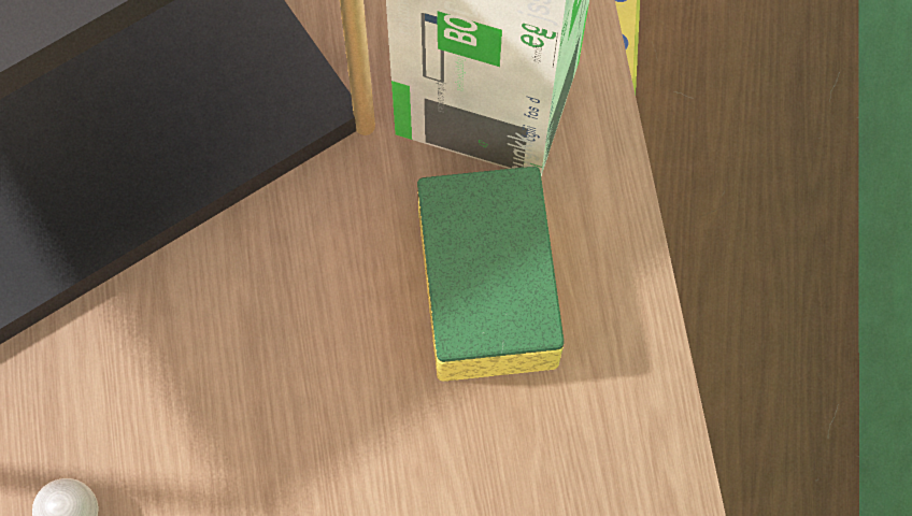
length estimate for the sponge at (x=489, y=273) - 0.094 meters
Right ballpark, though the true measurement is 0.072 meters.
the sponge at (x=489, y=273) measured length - 0.072 meters
